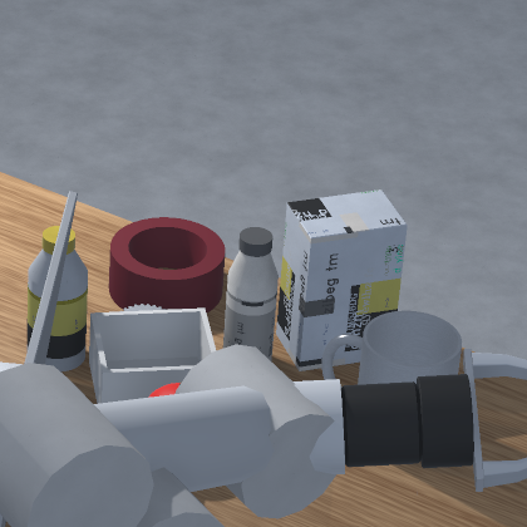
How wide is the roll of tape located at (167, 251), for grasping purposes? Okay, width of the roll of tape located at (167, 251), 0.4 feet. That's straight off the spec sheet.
0.4 feet
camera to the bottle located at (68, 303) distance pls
8.7 feet
